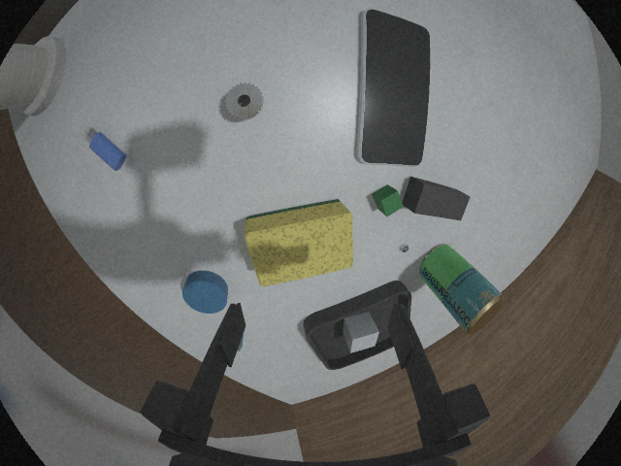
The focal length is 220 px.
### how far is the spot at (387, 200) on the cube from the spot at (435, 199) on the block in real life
The straight-line distance between the spot at (435, 199) on the block and the spot at (387, 200) on the cube is 5.9 centimetres.

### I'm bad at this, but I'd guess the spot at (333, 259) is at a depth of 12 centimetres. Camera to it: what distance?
The camera sees the spot at (333, 259) at a depth of 20.1 centimetres.

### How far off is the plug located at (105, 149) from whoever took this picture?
The z-distance from the camera to the plug located at (105, 149) is 12.4 centimetres.

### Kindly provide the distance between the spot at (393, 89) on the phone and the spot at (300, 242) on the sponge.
A straight line from the spot at (393, 89) on the phone to the spot at (300, 242) on the sponge would be 16.3 centimetres long.

